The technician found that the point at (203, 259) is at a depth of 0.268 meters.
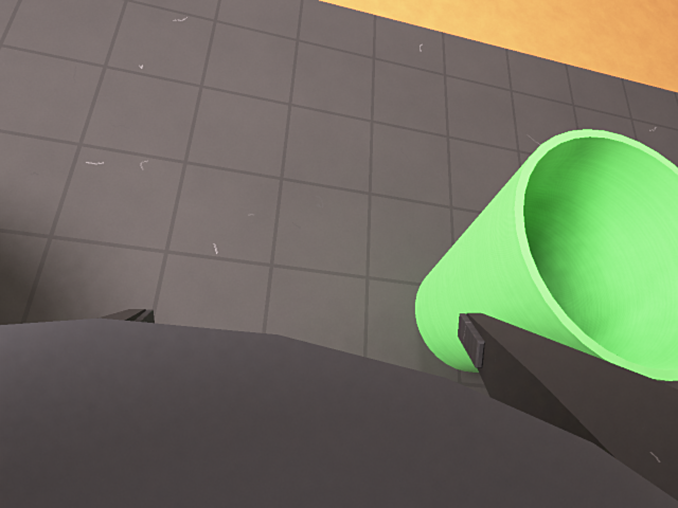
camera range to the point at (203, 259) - 0.268 meters
